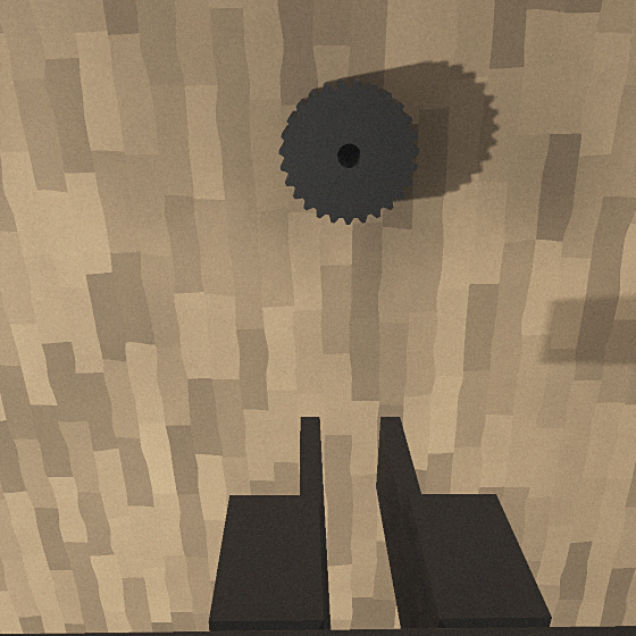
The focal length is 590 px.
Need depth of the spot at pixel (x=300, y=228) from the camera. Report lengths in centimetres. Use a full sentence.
The camera sees the spot at pixel (x=300, y=228) at a depth of 16 centimeters.
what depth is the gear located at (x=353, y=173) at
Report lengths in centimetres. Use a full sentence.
The depth of the gear located at (x=353, y=173) is 13 centimeters.
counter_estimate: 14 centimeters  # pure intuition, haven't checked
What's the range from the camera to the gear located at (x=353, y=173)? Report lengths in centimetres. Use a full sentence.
Relative to the camera, the gear located at (x=353, y=173) sits at a depth of 13 centimeters.
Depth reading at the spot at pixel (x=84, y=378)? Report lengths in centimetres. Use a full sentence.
The camera is separated from the spot at pixel (x=84, y=378) by 18 centimeters.
